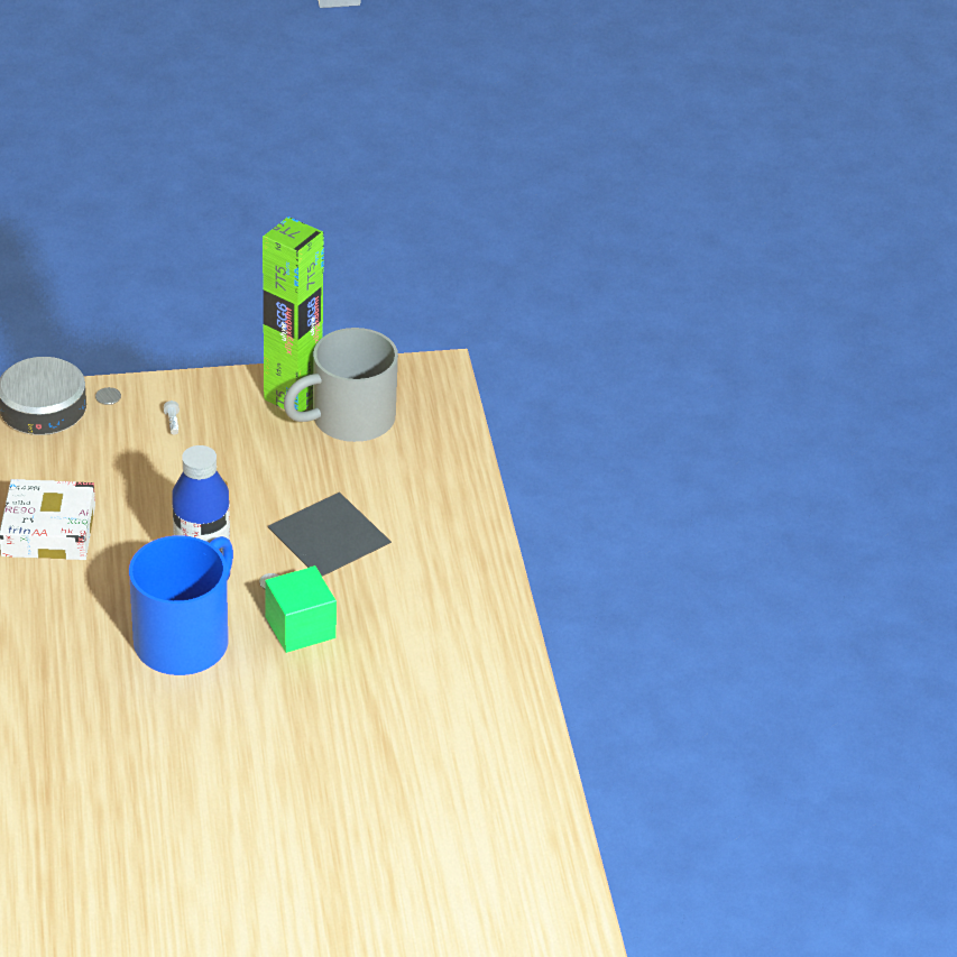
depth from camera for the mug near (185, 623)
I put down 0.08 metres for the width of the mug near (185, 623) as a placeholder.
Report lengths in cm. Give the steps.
True span ≈ 8.2 cm
Endpoints: (131, 604), (227, 606)
Apparent span = √((227 - 131)² + (606 - 604)²) = 96 px
Focal length ≈ 2480 px
Depth = focal length · true span / apparent span = 2480 · 8.2 / 96 = 211.8 cm
